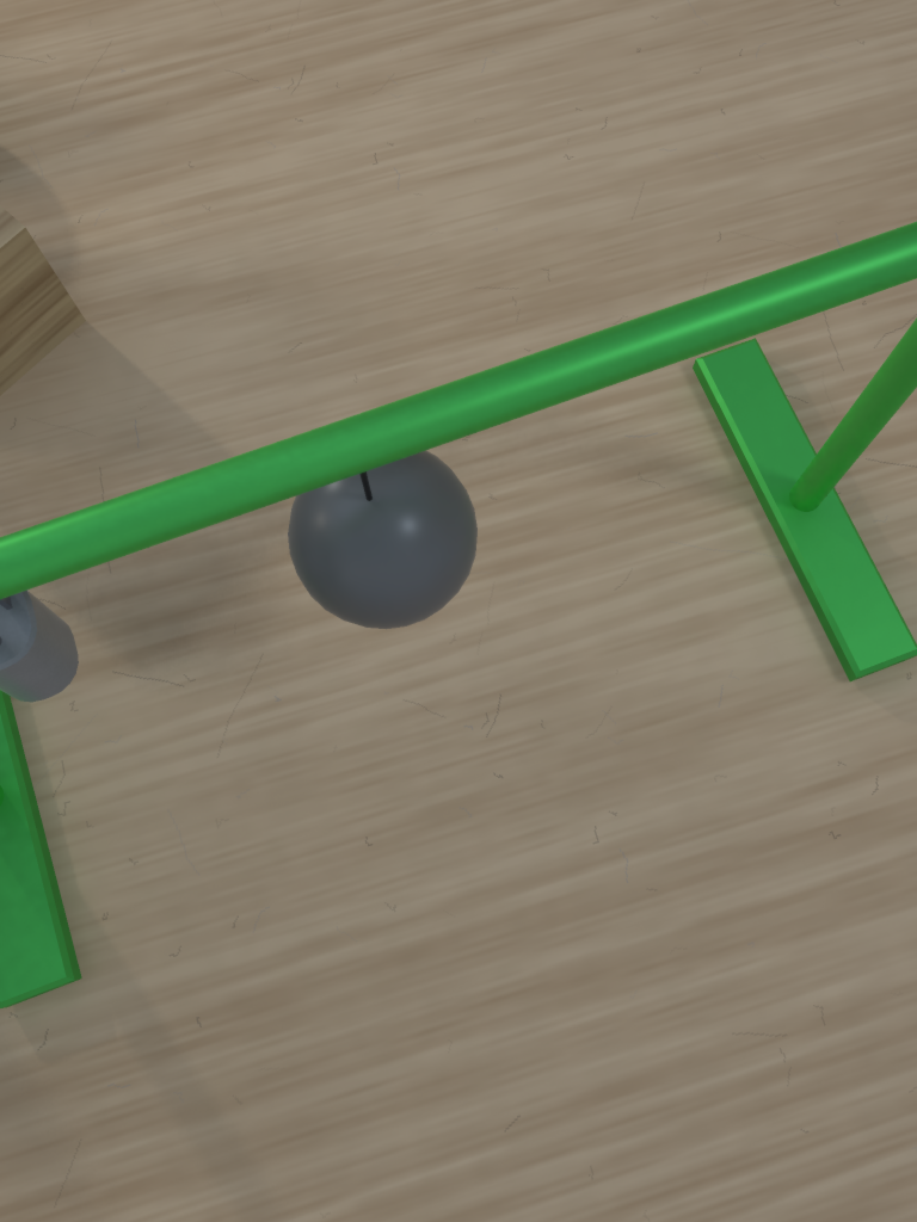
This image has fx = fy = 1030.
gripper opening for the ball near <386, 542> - 54 mm
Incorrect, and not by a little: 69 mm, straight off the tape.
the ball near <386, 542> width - 69 mm
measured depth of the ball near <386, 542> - 364 mm
